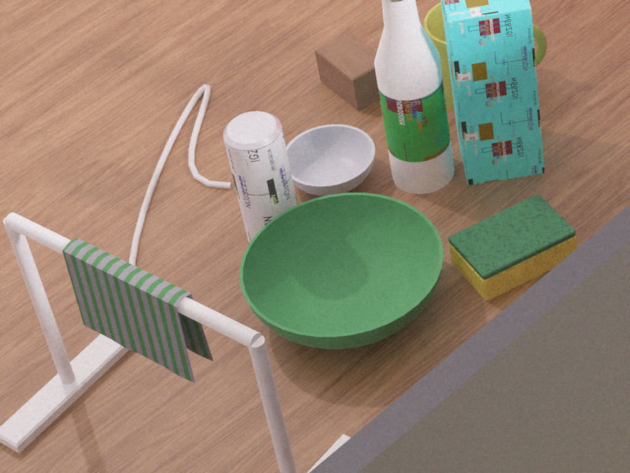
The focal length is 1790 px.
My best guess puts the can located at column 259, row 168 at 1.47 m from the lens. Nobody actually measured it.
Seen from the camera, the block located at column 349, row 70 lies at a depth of 1.79 m.
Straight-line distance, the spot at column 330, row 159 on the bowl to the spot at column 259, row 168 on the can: 0.17 m.
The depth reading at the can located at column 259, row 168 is 1.6 m.
